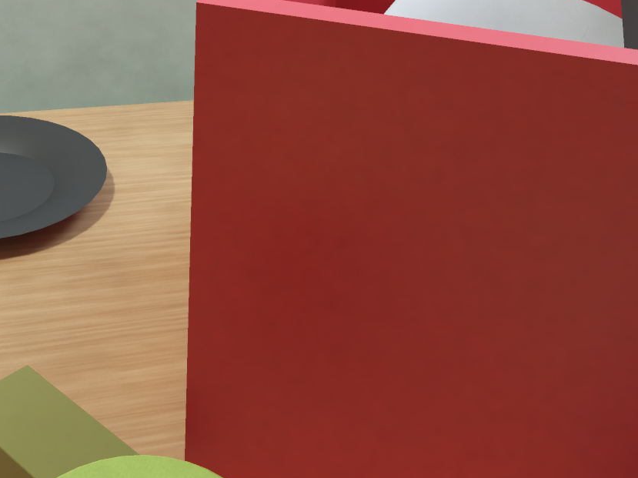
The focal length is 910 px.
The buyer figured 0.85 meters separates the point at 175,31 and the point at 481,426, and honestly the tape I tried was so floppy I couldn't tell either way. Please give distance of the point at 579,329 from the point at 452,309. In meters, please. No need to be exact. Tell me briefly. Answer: Roughly 0.05 meters in a straight line.
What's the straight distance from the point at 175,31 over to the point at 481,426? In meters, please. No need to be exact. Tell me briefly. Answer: approx 0.65 meters
